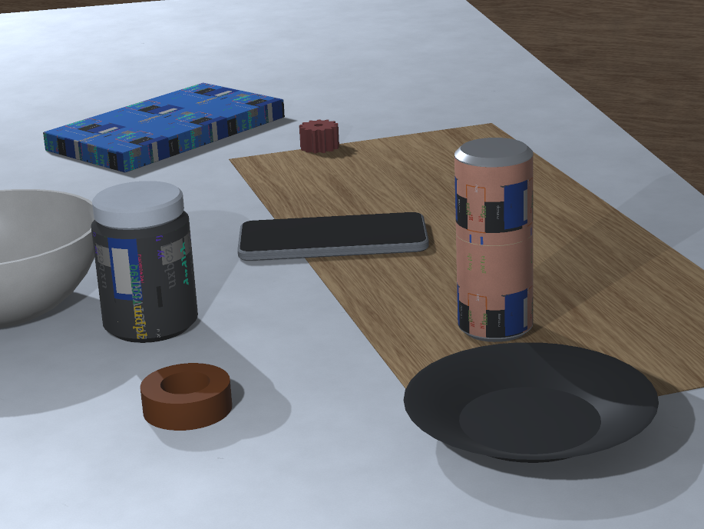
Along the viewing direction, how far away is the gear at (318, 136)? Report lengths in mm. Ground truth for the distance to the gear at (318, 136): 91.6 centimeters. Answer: Using the given value, 916 mm.
